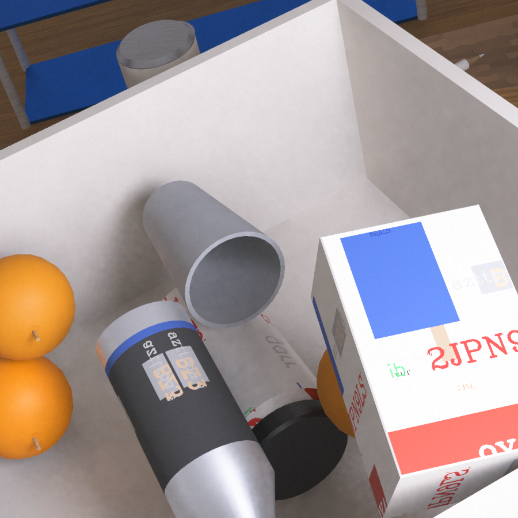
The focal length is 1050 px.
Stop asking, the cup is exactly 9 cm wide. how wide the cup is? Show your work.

Real size ≈ 9.0 cm (as stated)
There's nothing to calculate: the width is 9.0 cm.
